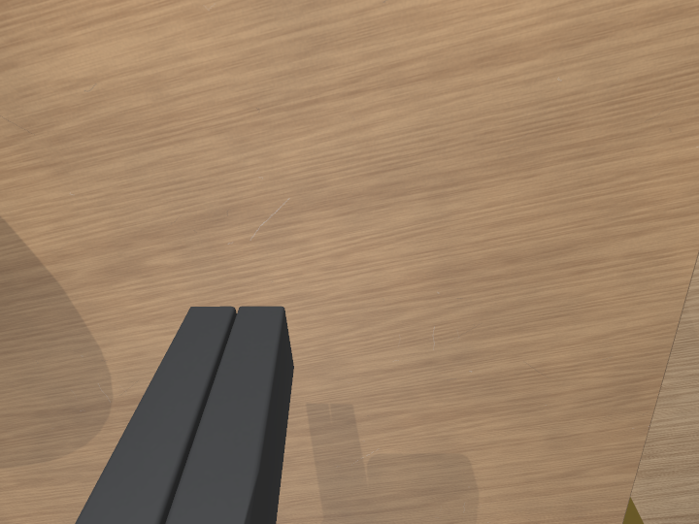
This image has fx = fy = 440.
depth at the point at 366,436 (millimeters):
236
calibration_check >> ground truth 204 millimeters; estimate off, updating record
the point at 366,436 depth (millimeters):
204
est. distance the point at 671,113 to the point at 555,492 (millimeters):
202
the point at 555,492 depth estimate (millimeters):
236
